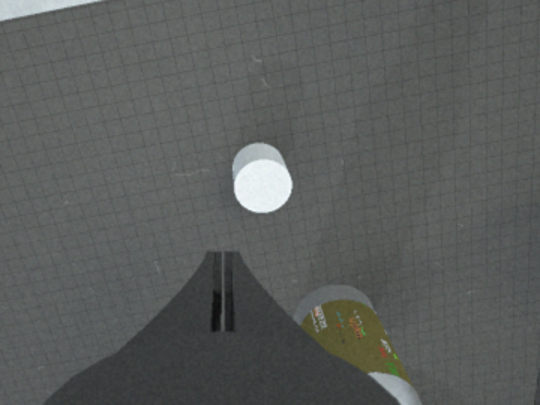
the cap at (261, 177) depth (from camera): 22.8 cm
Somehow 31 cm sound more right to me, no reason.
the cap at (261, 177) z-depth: 22.8 cm
